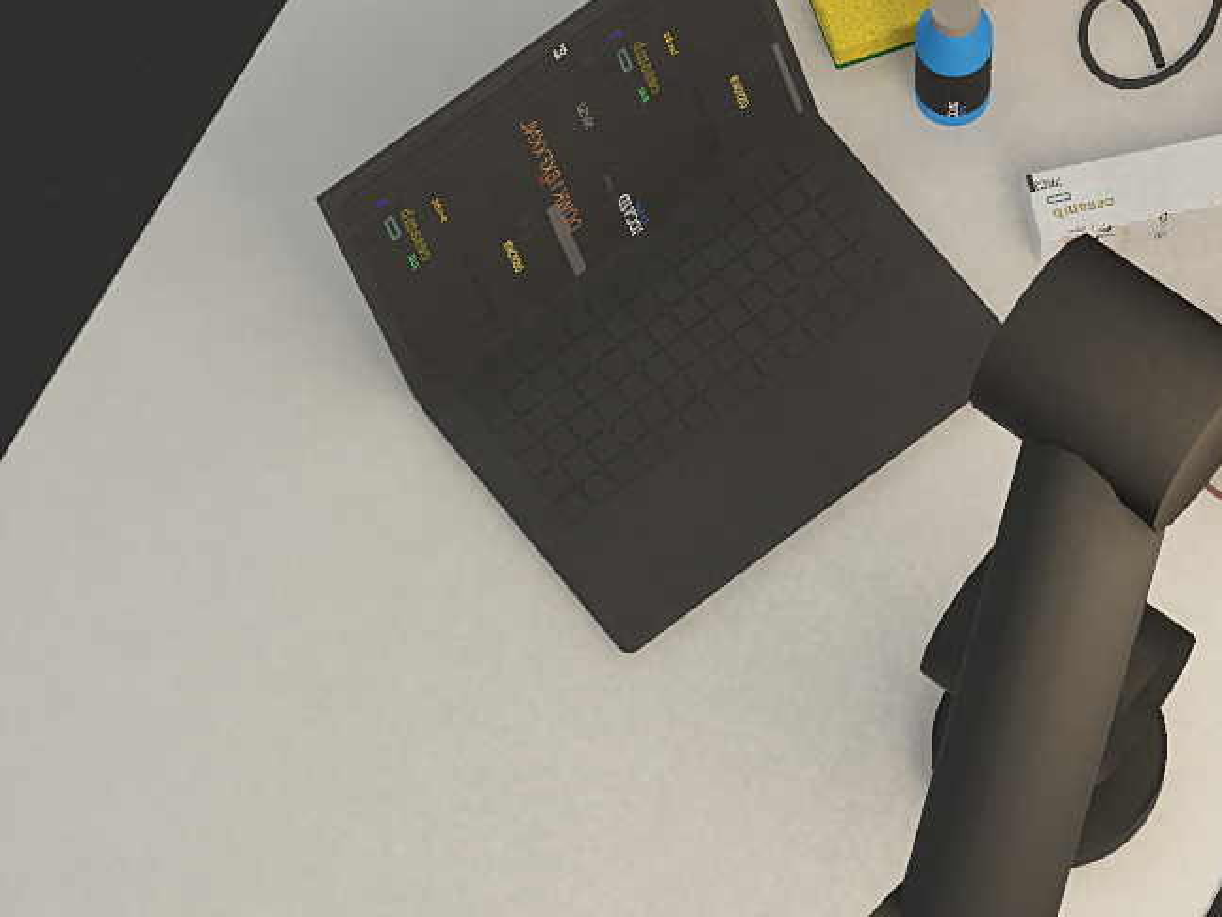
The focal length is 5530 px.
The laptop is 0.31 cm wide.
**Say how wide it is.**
About 0.31 meters, going by the photo. Is 0.31 cm a typo?

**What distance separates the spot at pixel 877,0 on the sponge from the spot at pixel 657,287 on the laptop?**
0.23 meters

